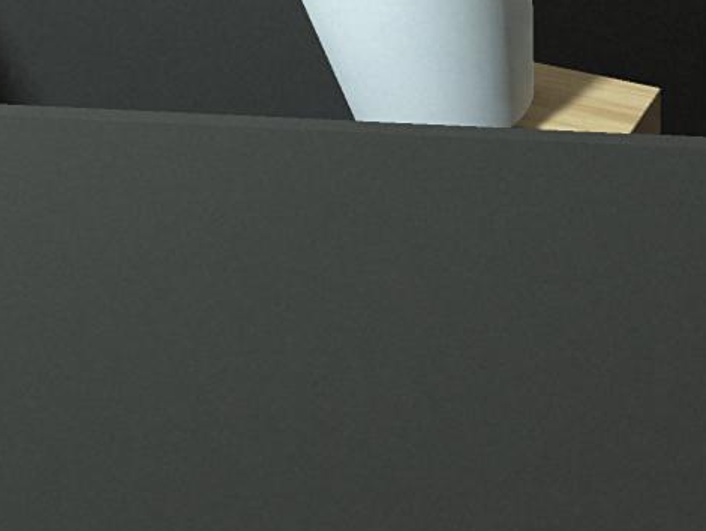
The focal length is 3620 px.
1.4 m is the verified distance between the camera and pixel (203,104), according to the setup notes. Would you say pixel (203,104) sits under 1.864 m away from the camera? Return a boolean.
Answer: True
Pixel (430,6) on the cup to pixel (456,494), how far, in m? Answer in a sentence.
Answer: A string stretched from pixel (430,6) on the cup to pixel (456,494) would measure 0.174 m.
